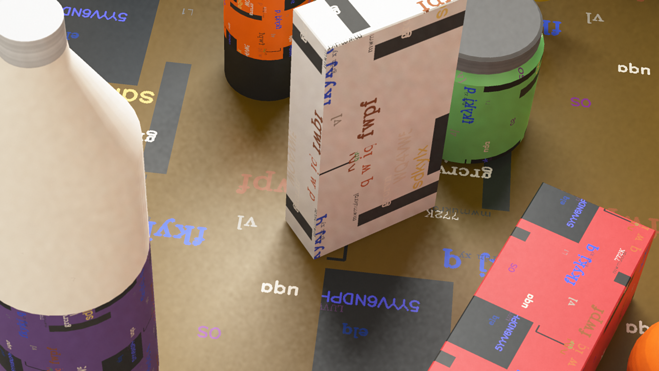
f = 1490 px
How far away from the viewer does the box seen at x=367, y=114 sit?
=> 34 inches, roughly.
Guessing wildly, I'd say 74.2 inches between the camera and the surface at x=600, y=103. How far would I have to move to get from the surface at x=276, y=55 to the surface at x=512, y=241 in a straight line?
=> Approximately 8.8 inches.
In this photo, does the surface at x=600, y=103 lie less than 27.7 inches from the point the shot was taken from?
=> no
